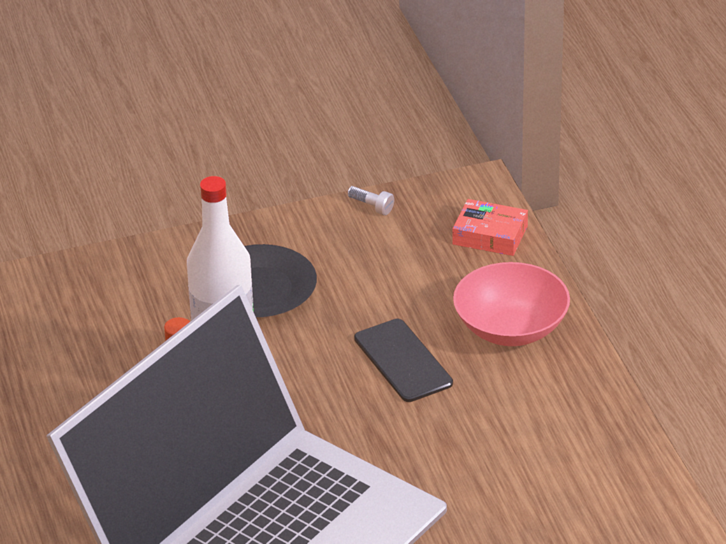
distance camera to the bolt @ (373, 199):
3.67 m
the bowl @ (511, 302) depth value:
3.51 m
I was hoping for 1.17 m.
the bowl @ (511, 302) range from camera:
3.51 m
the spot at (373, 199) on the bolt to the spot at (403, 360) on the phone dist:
0.32 m
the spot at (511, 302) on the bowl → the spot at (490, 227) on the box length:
0.13 m
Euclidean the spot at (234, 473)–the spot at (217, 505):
0.05 m
